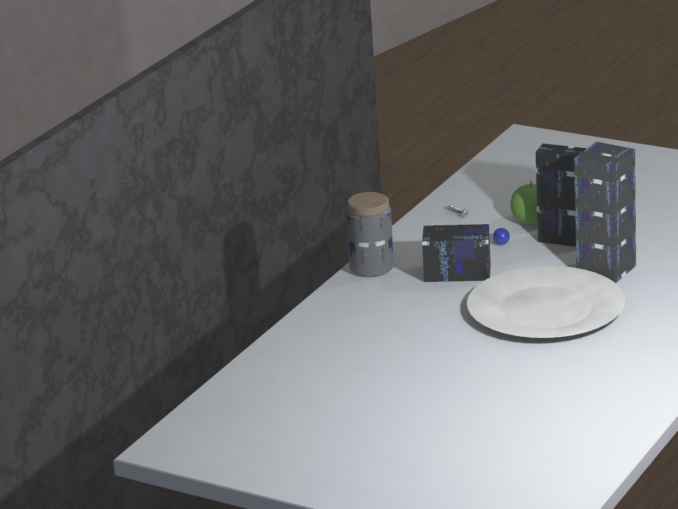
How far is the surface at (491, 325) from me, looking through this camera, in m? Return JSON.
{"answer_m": 3.98}
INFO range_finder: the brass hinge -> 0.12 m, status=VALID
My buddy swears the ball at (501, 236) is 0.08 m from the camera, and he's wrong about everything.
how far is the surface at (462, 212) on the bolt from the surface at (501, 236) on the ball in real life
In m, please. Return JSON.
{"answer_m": 0.14}
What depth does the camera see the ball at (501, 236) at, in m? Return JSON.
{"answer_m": 4.26}
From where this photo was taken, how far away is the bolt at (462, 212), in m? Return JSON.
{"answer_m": 4.38}
